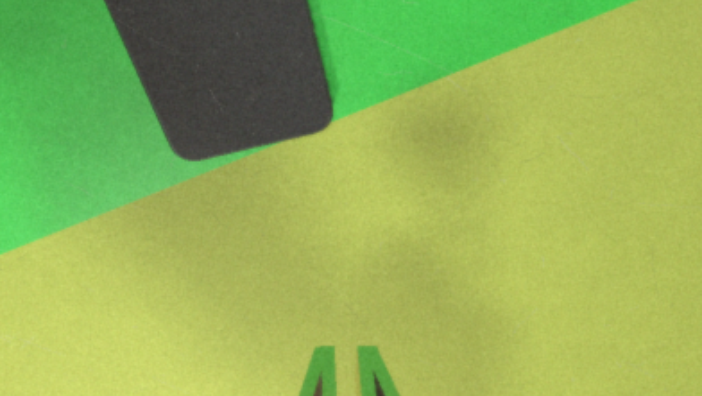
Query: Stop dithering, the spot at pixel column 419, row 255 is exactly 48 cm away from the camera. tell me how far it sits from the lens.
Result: 48 cm
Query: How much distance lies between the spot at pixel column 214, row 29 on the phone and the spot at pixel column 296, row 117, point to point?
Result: 7.1 cm
